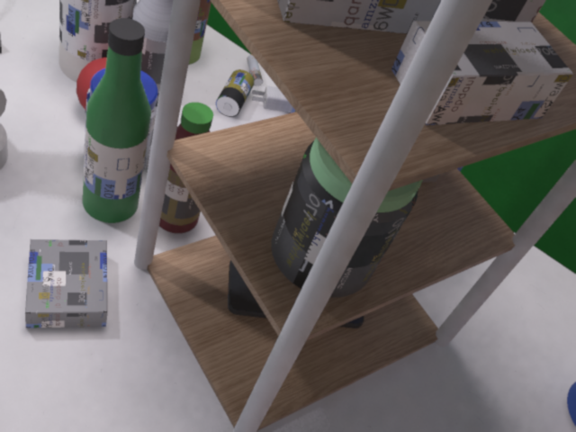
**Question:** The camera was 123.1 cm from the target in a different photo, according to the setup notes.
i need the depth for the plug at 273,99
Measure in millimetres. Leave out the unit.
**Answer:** 913

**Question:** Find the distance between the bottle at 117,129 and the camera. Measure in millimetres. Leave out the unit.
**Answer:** 643

